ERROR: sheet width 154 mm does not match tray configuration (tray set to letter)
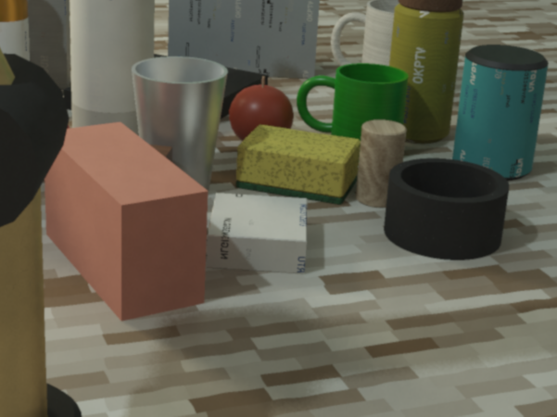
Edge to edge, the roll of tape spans 91 mm.
